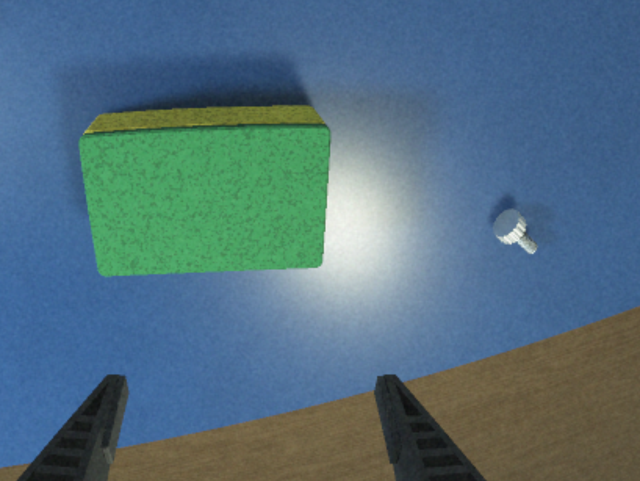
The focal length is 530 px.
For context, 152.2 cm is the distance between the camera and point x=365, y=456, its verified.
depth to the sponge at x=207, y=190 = 24.3 cm
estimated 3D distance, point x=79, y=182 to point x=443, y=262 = 22.9 cm
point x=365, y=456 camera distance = 152.2 cm
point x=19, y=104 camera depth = 24.3 cm
